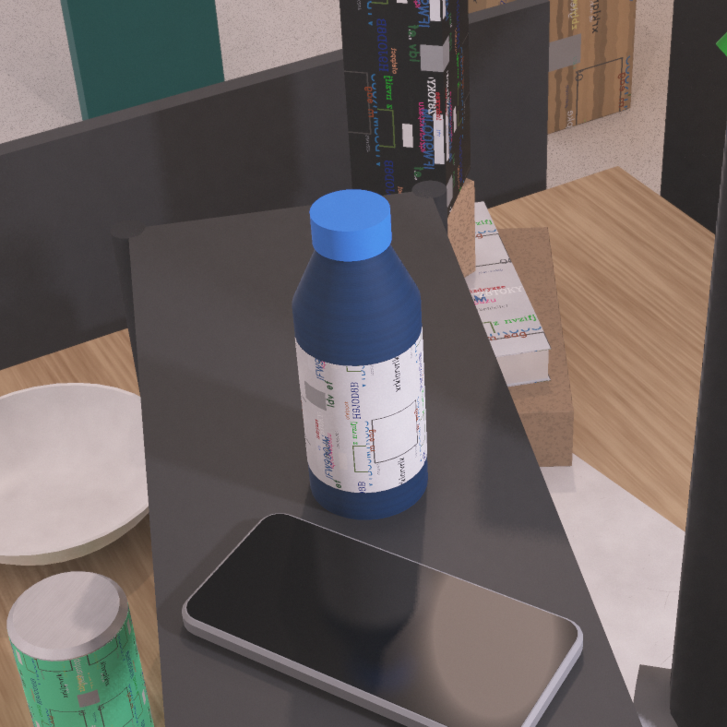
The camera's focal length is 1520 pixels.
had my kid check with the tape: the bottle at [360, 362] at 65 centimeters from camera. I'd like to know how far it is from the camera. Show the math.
Distance = 65.0 cm (given)
So the depth is 65.0 cm.
